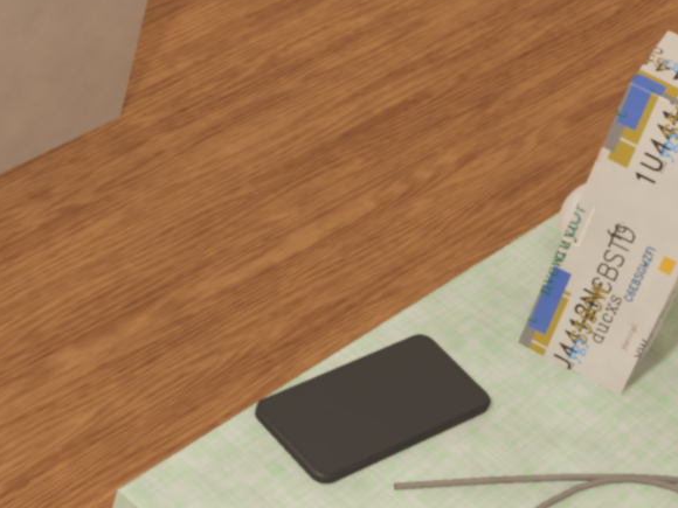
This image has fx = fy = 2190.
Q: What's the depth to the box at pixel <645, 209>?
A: About 131cm.
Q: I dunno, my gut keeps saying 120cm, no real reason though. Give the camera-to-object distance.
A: About 131cm.
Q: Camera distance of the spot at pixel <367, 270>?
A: About 283cm.
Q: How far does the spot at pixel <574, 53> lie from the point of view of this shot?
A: About 332cm.
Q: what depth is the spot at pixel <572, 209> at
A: About 146cm.
